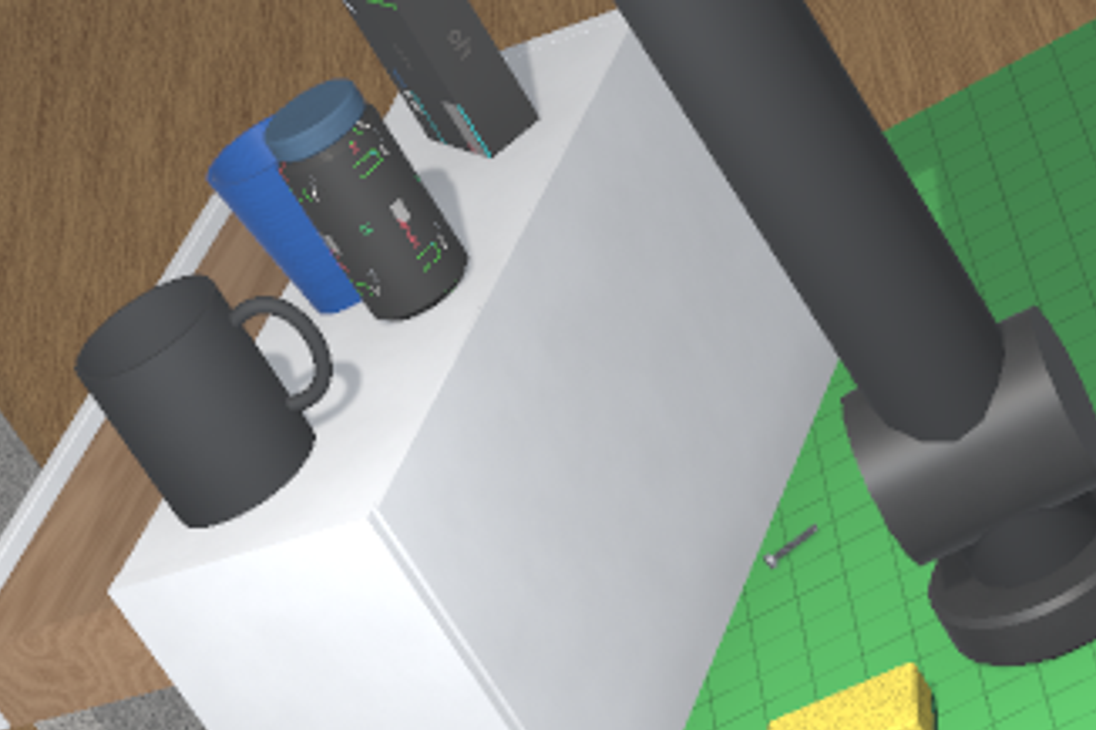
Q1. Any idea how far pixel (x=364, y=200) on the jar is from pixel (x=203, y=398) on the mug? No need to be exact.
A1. about 16cm

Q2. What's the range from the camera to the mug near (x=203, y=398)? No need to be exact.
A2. about 219cm

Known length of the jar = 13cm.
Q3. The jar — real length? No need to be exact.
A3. 13cm

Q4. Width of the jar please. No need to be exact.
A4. about 6cm

